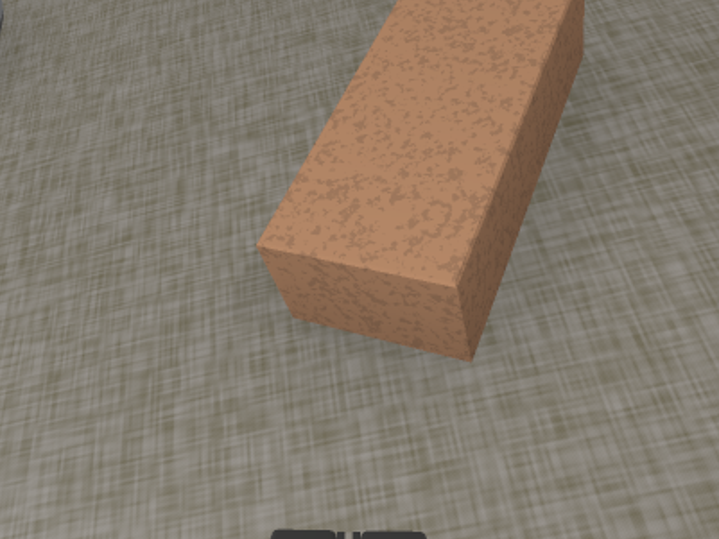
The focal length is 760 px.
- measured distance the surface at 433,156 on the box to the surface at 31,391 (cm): 15.1
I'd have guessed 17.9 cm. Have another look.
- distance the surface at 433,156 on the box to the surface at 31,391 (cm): 15.1
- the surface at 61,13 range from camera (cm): 39.2
